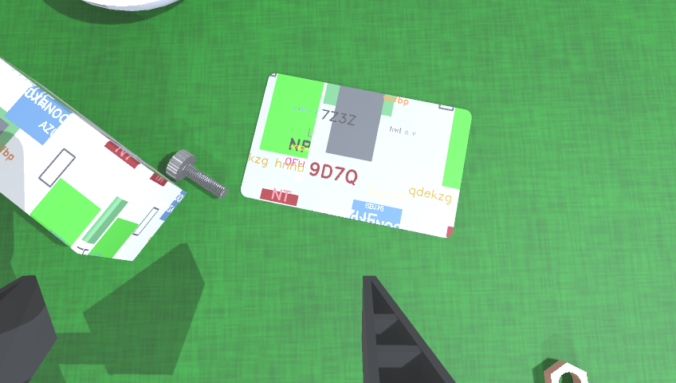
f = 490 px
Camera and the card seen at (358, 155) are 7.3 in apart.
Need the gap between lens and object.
7.3 in.
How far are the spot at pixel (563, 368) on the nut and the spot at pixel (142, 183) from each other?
5.8 in.
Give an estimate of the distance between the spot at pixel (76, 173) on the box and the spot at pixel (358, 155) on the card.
3.7 in.
